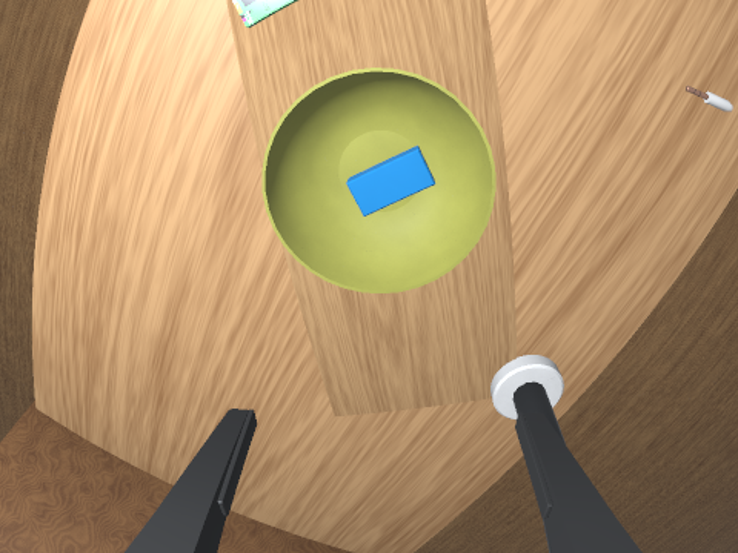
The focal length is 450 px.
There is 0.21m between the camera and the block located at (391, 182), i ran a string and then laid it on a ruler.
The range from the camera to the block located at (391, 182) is 0.21m.
